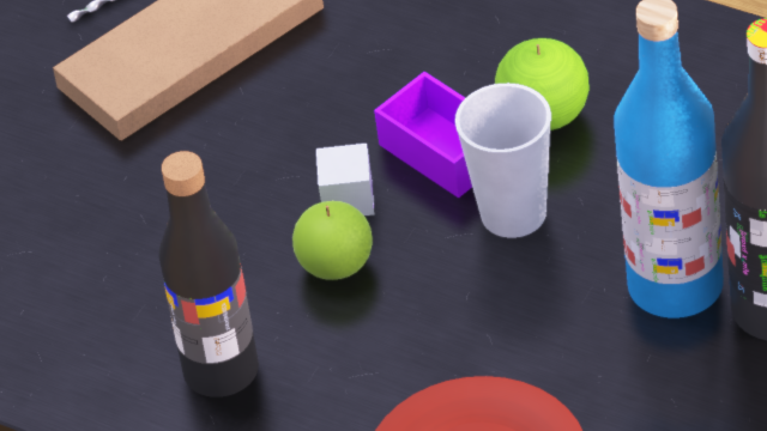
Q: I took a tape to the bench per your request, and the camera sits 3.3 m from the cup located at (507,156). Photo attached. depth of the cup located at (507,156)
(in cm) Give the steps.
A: Depth ≈ 330.0 cm (given)
So the depth is 330.0 cm.
